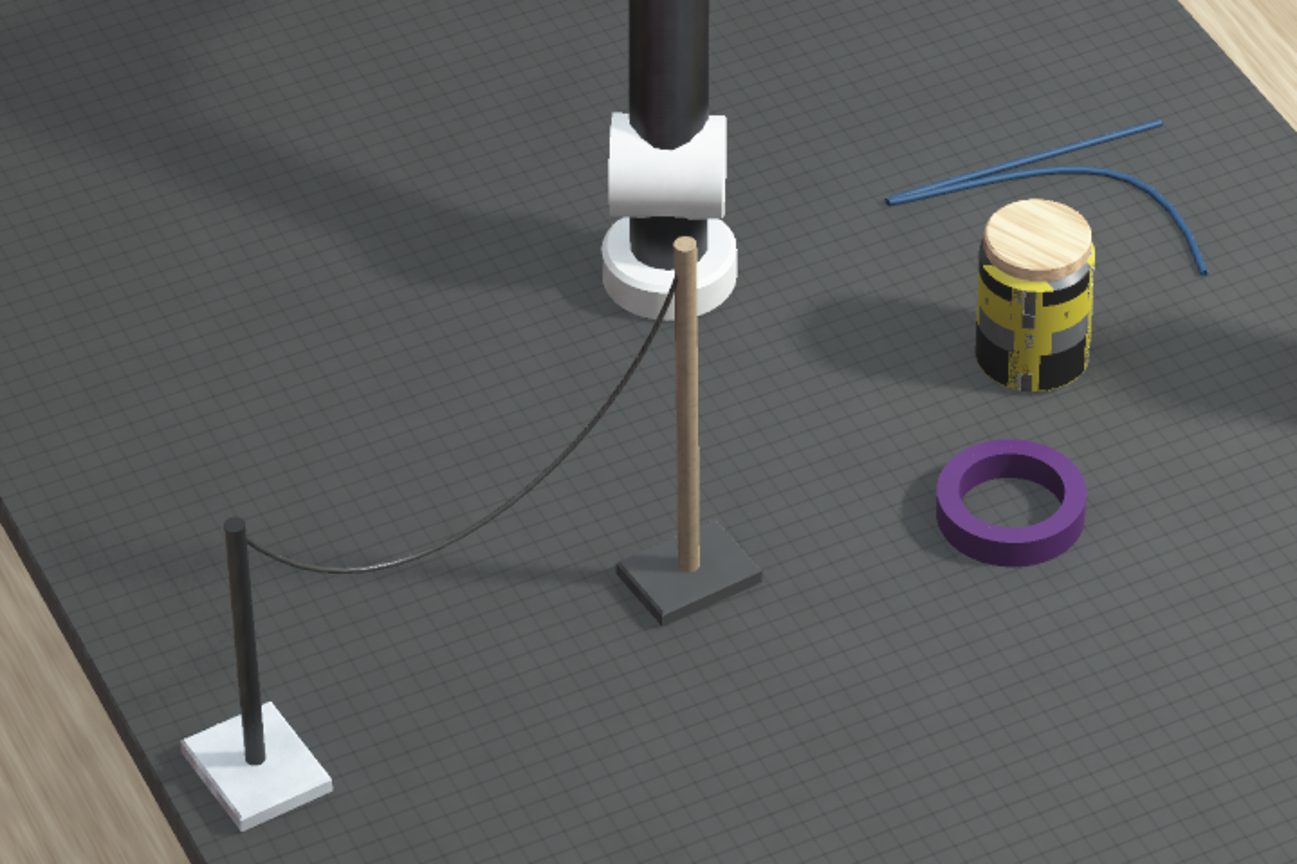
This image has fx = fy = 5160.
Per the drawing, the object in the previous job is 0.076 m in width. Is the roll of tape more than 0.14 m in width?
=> no
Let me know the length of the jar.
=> about 0.14 m
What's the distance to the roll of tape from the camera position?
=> about 3.64 m
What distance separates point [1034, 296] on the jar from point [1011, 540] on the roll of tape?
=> about 0.19 m
